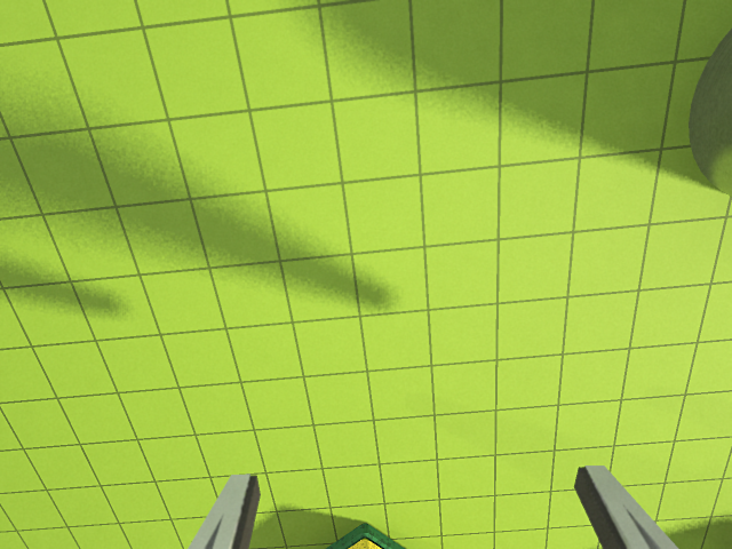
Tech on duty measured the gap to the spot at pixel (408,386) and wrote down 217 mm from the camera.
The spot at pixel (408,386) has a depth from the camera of 217 mm.
